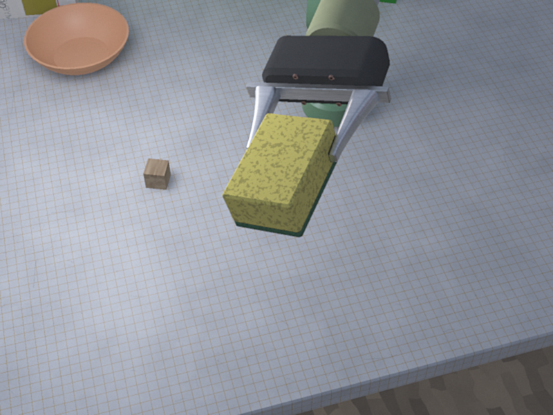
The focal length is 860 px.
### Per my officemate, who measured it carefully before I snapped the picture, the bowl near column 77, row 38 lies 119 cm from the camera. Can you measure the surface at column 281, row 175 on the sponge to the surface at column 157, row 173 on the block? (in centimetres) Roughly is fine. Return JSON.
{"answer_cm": 35}

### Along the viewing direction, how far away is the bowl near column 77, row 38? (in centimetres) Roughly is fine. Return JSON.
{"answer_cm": 119}

